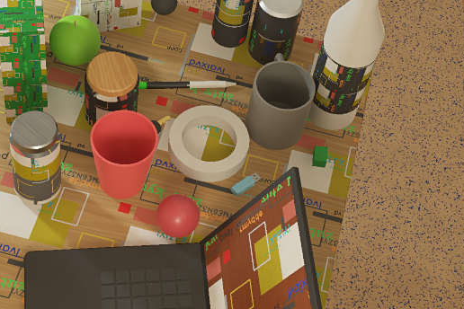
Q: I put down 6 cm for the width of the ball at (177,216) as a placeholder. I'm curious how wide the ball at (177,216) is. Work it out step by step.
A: Distance ~ 136.8 cm
Edges: (156, 216), (199, 216)
Size in pixels = 199 - 156 = 43 px
Focal length ~ 1070 px
Actual size = distance * size in pixels / focal length = 136.8 * 43 / 1070 = 5.5 cm
